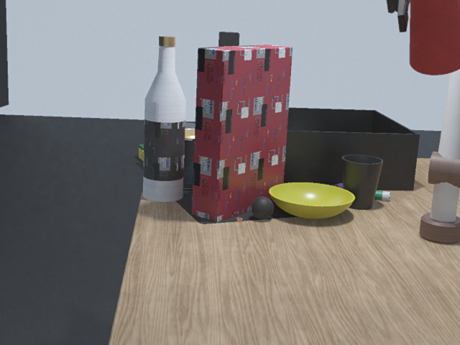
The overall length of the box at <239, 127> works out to 0.3 m.
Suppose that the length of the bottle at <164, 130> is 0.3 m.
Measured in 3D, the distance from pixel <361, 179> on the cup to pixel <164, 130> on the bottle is 0.4 m.
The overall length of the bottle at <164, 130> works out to 0.3 m.
